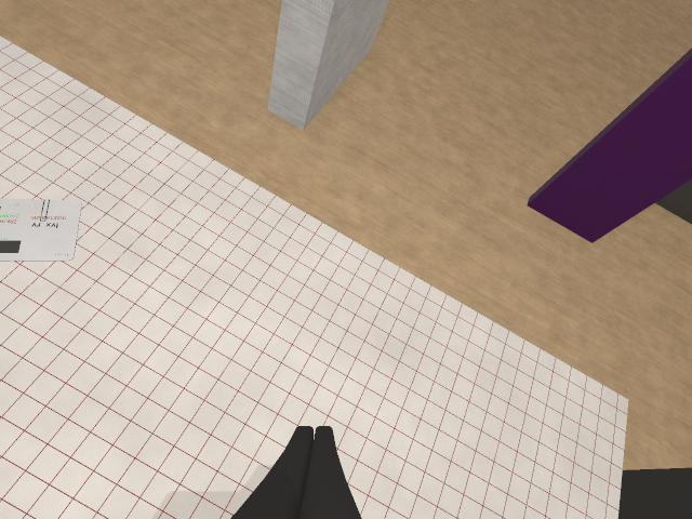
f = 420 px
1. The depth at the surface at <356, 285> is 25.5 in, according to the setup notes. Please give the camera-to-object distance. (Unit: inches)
25.5
